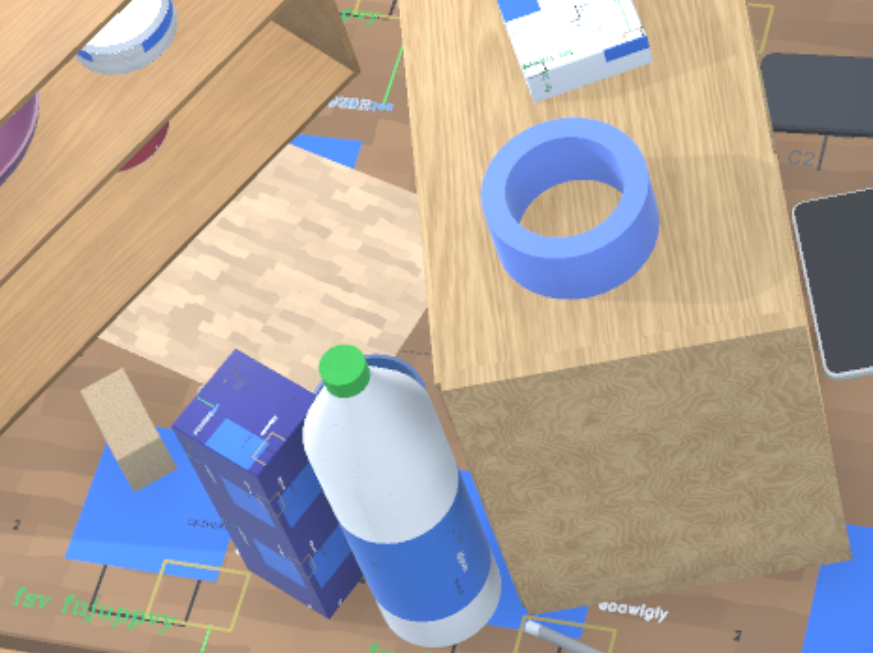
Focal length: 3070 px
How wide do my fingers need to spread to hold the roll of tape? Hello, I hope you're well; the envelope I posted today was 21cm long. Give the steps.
Depth ~ 190.9 cm
Edges: (493, 234), (650, 182)
Apparent span = sqrt((650 - 493)**2 + (234 - 182)**2) = 165 px
Actual span = depth * apparent span / focal length = 190.9 * 165 / 3070 = 10.3 cm
